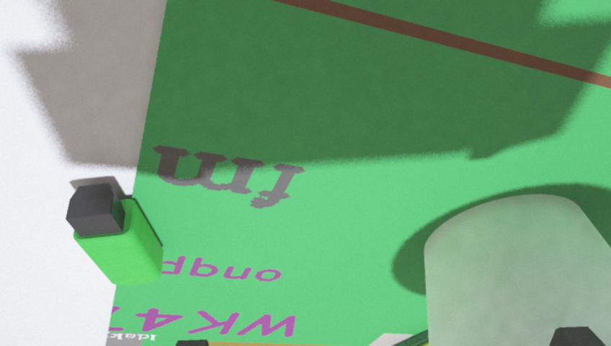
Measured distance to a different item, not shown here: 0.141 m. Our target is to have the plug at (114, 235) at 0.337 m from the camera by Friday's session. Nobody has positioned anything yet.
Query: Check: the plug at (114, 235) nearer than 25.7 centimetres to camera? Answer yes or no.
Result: yes
